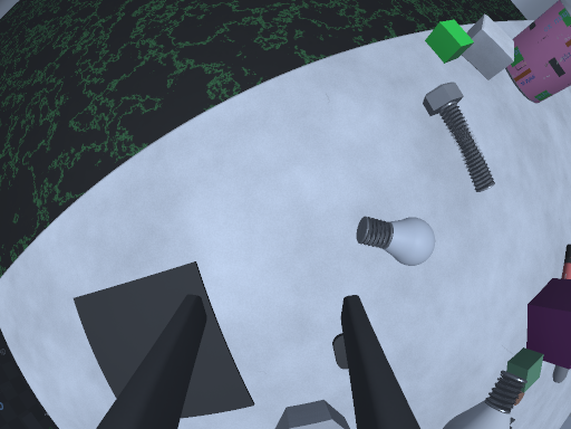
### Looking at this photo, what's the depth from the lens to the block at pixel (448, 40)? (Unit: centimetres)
13.4

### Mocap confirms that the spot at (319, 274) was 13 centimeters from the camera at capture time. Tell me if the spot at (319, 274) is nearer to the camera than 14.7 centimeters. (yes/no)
yes

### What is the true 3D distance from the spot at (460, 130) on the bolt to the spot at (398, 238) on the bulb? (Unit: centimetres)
8.8

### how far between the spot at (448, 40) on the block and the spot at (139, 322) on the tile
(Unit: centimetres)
28.6

